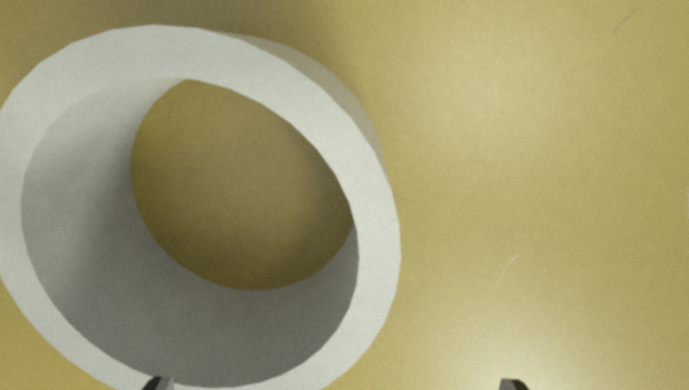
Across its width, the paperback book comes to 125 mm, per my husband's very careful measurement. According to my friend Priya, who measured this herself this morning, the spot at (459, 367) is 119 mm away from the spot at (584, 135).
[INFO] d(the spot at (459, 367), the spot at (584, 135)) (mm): 119
